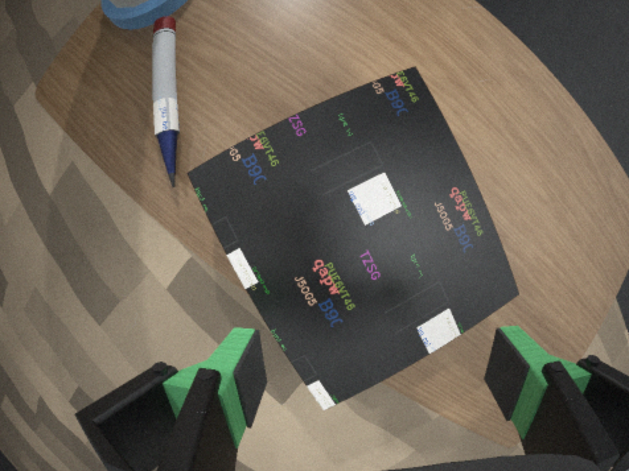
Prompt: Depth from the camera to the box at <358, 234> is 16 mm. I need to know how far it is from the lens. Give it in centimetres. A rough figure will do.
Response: About 16 cm, going by the photo. Is 16 mm a typo?

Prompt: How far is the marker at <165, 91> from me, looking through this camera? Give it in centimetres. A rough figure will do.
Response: 18 cm

